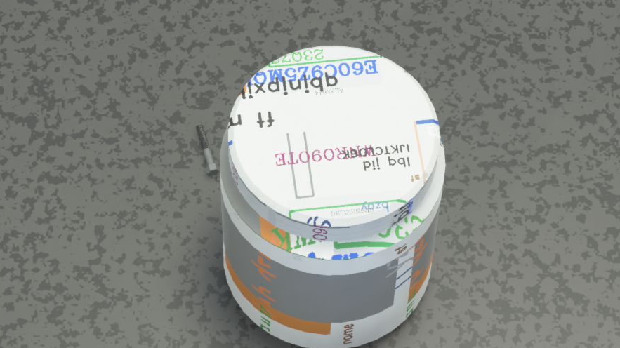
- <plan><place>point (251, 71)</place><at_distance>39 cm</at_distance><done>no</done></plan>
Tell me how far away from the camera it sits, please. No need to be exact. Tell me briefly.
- Estimated at 87 cm.
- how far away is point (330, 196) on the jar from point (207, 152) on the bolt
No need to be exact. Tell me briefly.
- 13 cm or so.
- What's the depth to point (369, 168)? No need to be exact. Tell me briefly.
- Depth: 73 cm.
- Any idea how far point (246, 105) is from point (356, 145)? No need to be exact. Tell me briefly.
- About 4 cm apart.
